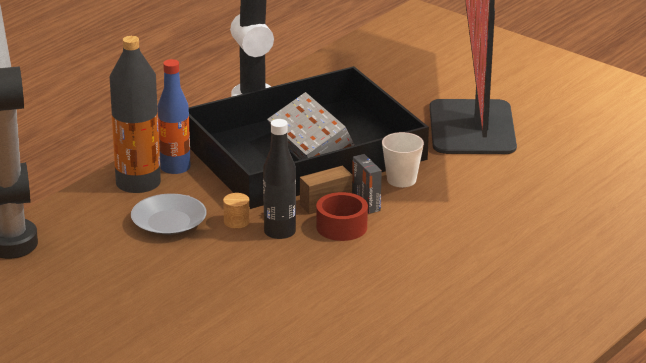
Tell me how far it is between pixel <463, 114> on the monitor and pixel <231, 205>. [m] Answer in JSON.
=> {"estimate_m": 0.64}
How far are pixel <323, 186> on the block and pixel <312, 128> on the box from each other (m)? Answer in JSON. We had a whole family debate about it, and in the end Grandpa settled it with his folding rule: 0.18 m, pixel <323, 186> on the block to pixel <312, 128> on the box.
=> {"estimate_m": 0.18}
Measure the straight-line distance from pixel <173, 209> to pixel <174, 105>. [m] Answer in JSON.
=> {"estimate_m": 0.21}
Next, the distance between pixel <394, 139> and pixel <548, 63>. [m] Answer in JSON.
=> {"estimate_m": 0.59}
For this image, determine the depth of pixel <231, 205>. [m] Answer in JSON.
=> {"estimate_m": 3.46}
